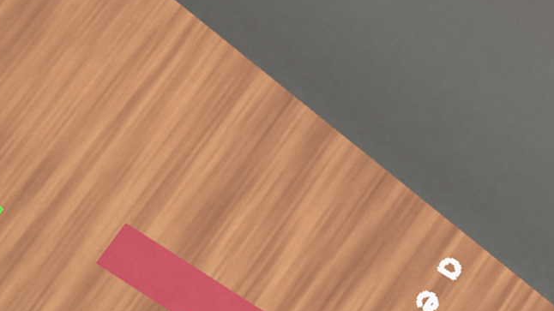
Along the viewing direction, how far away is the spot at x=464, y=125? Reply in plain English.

The distance between the lens and the spot at x=464, y=125 is 19.9cm.

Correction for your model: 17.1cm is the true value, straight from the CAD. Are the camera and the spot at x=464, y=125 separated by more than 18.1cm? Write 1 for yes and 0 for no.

0

